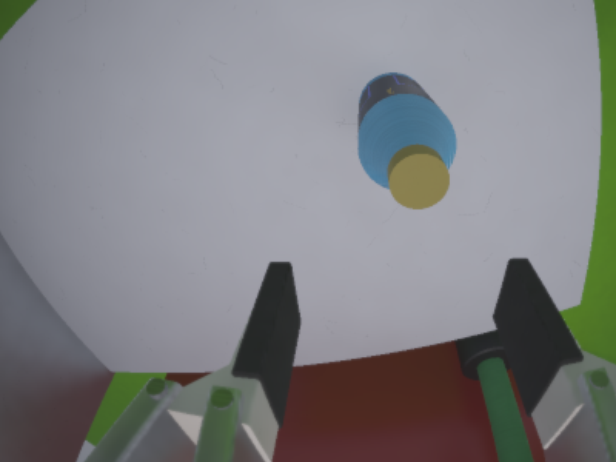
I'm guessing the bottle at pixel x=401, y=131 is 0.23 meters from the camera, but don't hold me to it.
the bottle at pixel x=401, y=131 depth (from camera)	0.174 meters.
